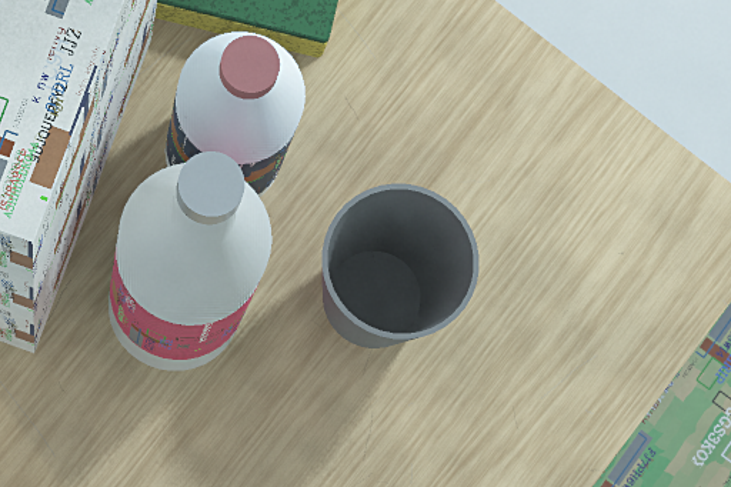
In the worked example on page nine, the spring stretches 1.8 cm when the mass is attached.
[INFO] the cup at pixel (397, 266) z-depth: 138.9 cm
